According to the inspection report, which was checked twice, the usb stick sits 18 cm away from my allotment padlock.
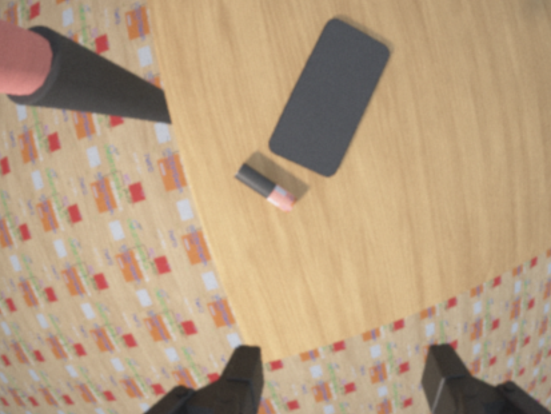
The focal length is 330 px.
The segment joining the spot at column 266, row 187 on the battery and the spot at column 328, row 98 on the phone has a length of 11 cm.
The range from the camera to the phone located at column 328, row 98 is 32 cm.
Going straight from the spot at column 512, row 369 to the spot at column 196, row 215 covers 216 cm.
